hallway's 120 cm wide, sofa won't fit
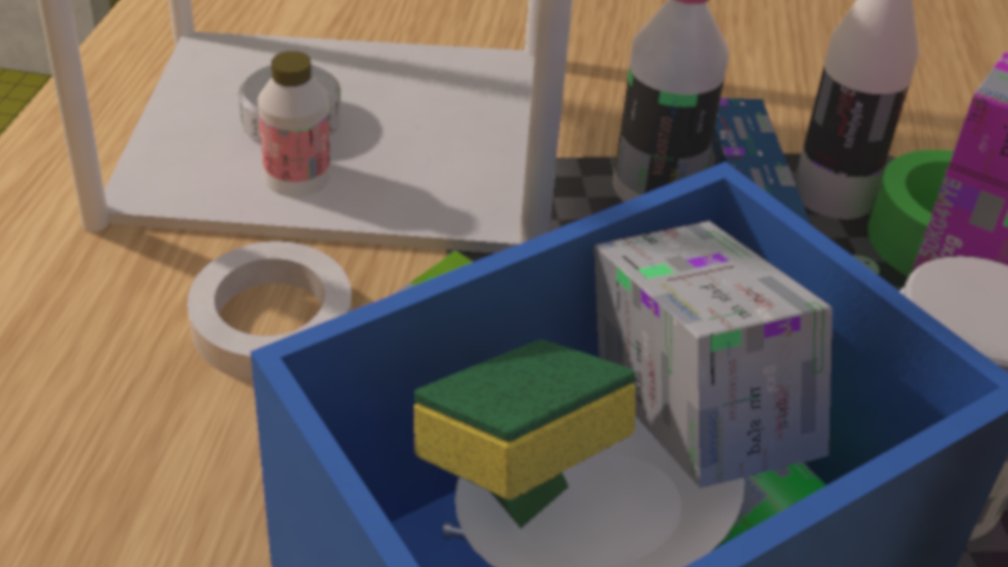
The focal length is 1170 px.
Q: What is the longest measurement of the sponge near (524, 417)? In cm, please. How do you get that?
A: Depth ≈ 55.5 cm
Endpoints: (427, 459), (634, 374)
Span in the image = √((634 − 427)² + (459 − 374)²) = 224 px
Actual span = depth × span in the image ÷ focal length = 55.5 × 224 ÷ 1170 = 10.6 cm
